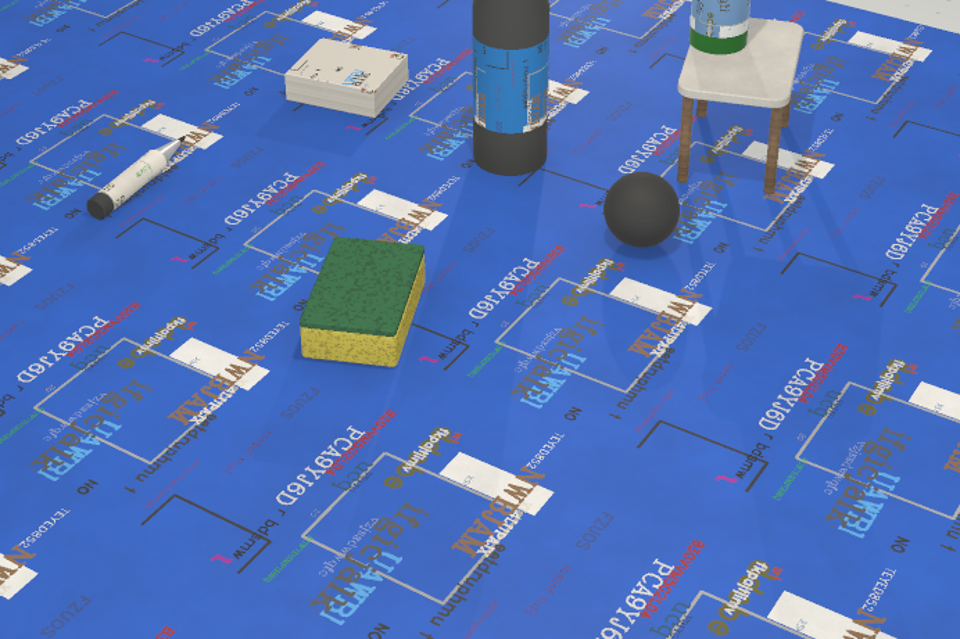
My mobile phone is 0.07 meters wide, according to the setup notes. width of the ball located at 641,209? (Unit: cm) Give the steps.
Distance from the camera ≈ 127.9 cm
Edges: (604, 209), (679, 209)
Span in the image = 679 − 604 = 75 px
Focal length ≈ 1730 px
Real span = distance from the camera × span in the image / focal length = 127.9 × 75 / 1730 = 5.5 cm
